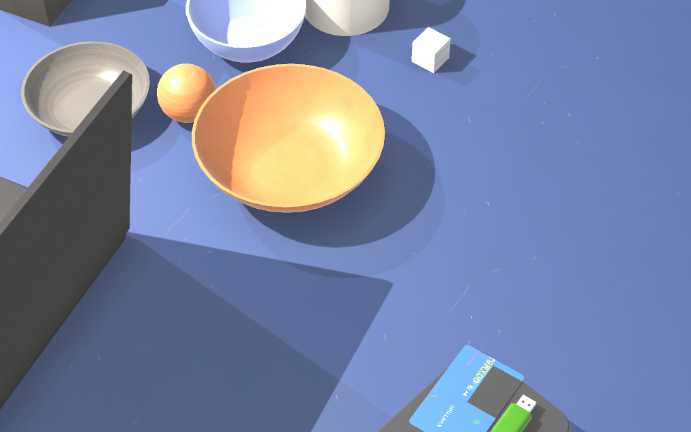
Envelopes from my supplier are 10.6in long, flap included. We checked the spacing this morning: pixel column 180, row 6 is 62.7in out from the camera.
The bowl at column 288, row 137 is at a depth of 57.4in.
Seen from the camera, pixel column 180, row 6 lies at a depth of 62.7in.
